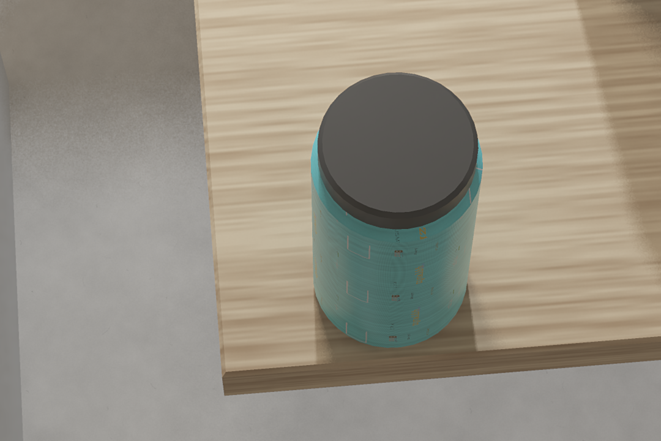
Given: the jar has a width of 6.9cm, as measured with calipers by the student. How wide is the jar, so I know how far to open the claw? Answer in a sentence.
The physical width of the jar comes out to 6.9cm.
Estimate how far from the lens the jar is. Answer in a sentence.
Relative to the camera, the jar sits at a depth of 97.3cm.
